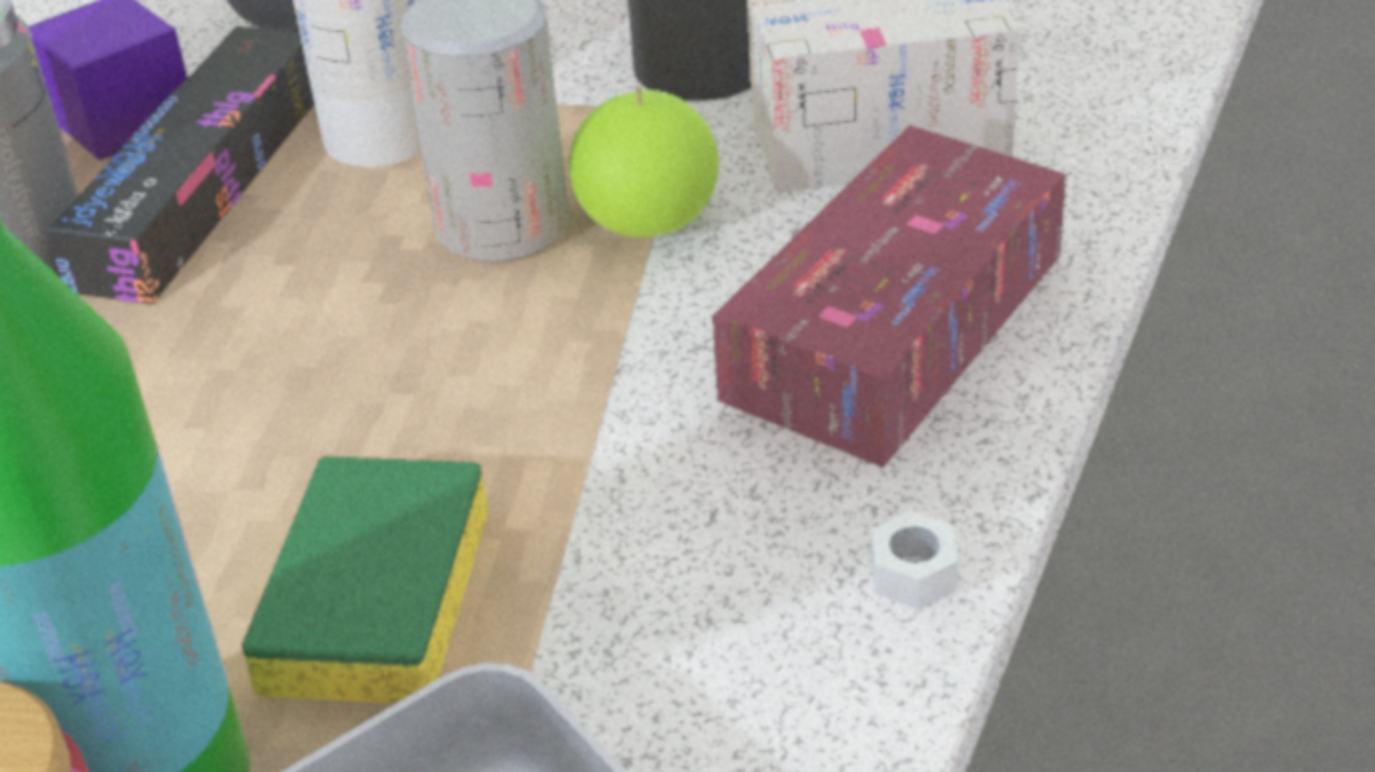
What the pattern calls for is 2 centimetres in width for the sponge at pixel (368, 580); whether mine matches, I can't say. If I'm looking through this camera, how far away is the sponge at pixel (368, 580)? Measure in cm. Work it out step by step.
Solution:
True size ~ 7.2 cm
Endpoints: (279, 552), (458, 606)
Size in pixels = sqrt((458 - 279)**2 + (606 - 552)**2) = 187 px
Focal length ~ 1890 px
Distance from the camera = focal length * true size / size in pixels = 1890 * 7.2 / 187 = 72.8 cm
